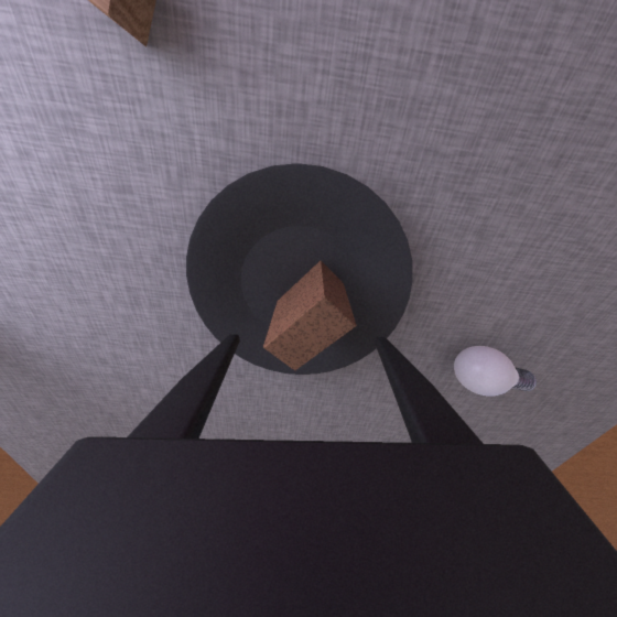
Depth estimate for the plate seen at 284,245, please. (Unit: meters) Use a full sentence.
Relative to the camera, the plate seen at 284,245 sits at a depth of 0.213 m.
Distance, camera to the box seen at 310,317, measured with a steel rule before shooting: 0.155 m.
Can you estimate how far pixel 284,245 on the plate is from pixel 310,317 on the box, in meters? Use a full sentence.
The segment joining pixel 310,317 on the box and pixel 284,245 on the plate has a length of 0.091 m.
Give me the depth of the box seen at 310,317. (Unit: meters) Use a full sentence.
The box seen at 310,317 sits 0.155 m from the camera.
